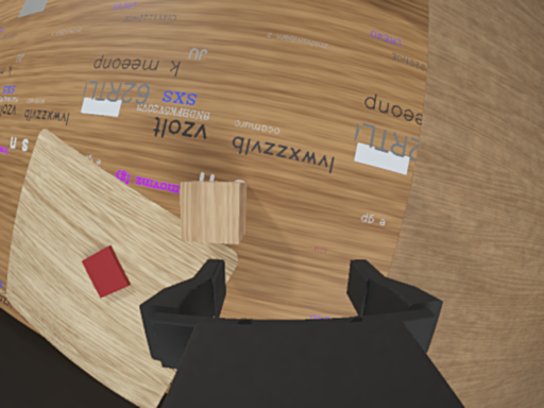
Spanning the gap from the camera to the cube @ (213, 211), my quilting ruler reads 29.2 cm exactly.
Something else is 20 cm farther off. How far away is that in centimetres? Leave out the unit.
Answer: 49.2
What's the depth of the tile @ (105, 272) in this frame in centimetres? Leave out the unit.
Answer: 36.2
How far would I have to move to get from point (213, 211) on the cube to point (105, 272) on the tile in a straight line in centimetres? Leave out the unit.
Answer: 22.5
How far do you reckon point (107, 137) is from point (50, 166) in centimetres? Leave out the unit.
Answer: 13.3
